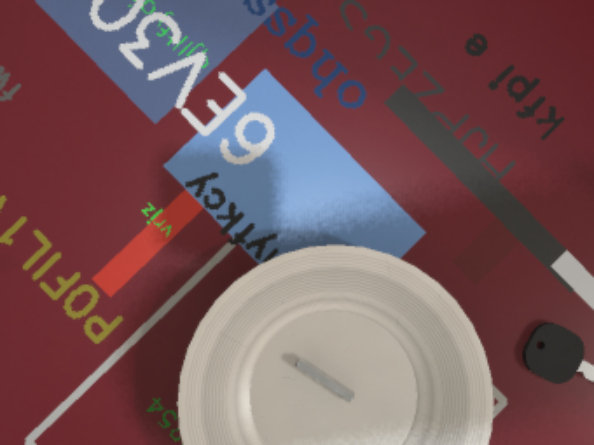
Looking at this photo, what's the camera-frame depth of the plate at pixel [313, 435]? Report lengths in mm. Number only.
220
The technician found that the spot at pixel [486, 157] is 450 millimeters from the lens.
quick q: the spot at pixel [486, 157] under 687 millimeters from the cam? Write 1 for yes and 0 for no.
1
